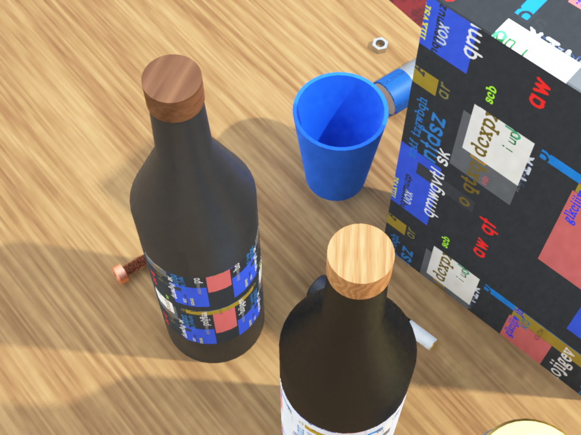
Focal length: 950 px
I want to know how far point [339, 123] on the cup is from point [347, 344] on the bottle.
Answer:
~33.3 centimeters.
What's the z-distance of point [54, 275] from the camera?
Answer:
~74.9 centimeters.
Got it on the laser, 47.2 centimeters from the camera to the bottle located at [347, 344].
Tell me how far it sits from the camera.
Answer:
47.2 centimeters.
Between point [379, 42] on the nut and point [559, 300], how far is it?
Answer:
~32.8 centimeters.
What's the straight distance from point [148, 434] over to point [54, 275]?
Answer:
~15.2 centimeters.
